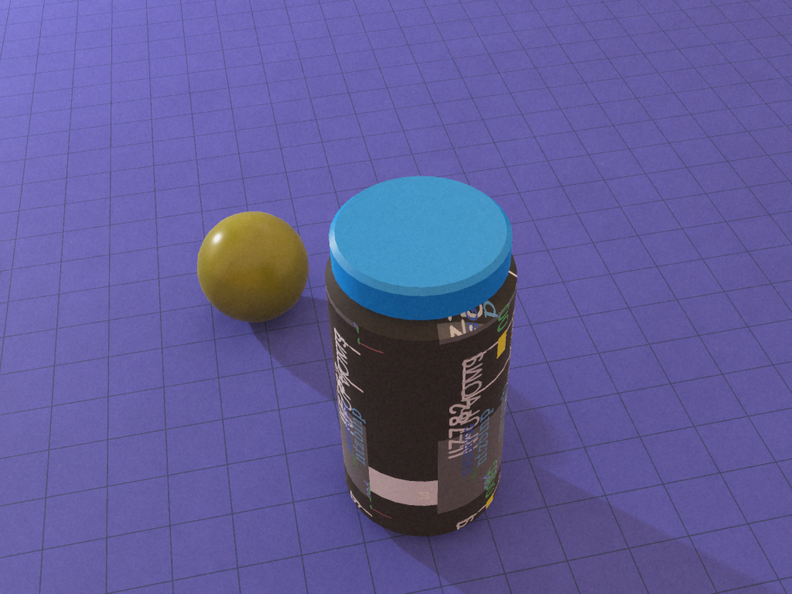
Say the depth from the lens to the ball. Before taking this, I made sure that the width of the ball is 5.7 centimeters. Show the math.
Real size ≈ 5.7 cm (as stated)
Edges: (197, 266), (308, 266)
Apparent size = 308 − 197 = 111 px
Focal length ≈ 960 px
Distance from the camera = focal length × real size ÷ apparent size = 960 × 5.7 ÷ 111 = 49.3 cm
